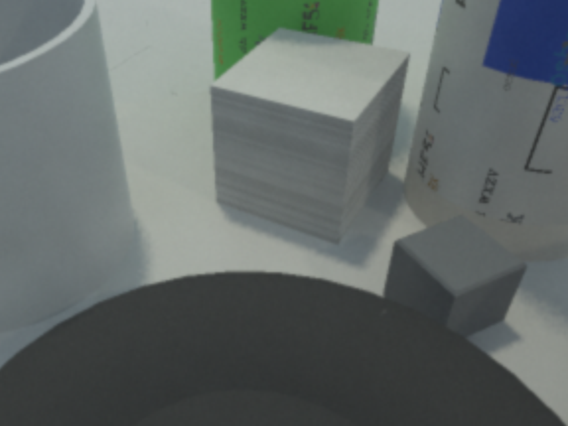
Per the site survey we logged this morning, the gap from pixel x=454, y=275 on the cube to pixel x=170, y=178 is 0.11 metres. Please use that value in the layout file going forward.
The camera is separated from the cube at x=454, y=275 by 0.156 metres.
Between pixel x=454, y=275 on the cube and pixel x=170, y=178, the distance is 0.11 metres.
